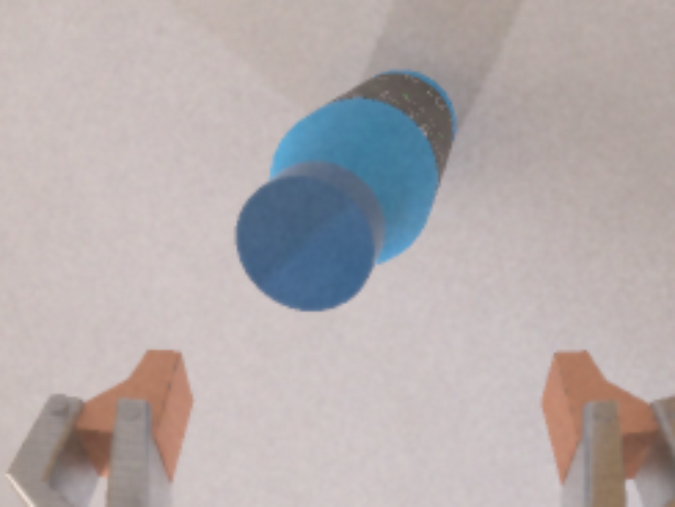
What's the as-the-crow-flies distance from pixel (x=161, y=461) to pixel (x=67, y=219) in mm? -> 237 millimeters
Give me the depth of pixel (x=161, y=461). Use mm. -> 119 millimeters
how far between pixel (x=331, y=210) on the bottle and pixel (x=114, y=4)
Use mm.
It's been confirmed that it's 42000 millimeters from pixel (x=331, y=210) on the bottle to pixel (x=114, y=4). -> About 204 millimeters, going by the photo. Is 42000 millimeters a typo?
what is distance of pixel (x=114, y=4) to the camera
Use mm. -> 274 millimeters
